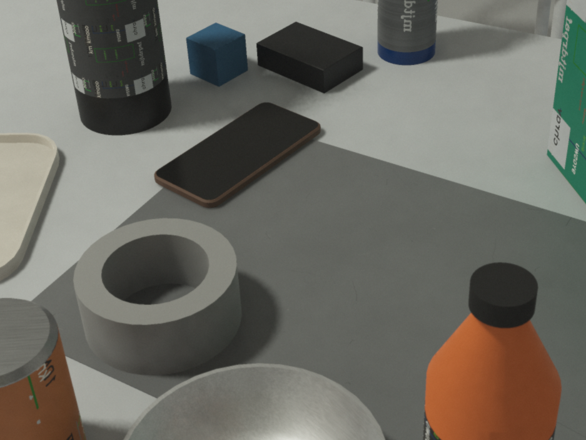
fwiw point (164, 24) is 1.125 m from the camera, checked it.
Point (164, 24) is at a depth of 1.125 m.
